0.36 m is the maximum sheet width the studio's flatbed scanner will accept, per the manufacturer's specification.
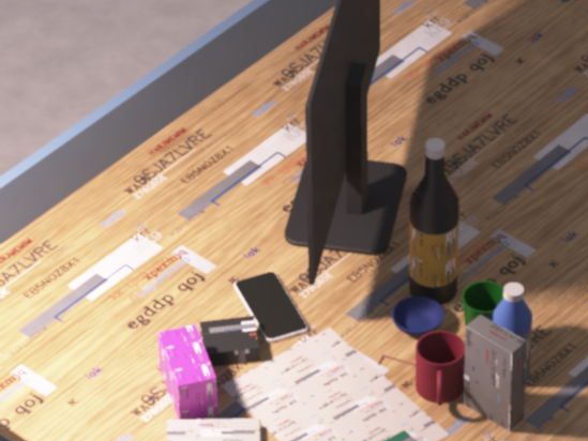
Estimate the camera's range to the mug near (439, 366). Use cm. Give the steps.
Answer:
Actual span ≈ 7.3 cm
Opposite edges: (416, 368), (464, 368)
Apparent span = 464 - 416 = 48 px
Focal length ≈ 3400 px
Depth = focal length * actual span / apparent span = 3400 * 7.3 / 48 = 517.1 cm
